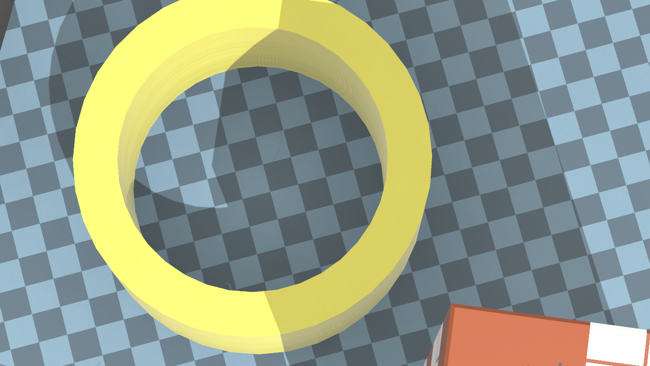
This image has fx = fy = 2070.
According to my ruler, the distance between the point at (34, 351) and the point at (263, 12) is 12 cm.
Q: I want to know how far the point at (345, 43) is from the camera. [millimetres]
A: 564
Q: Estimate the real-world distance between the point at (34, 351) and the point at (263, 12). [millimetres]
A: 120
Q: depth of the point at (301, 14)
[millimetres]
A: 566
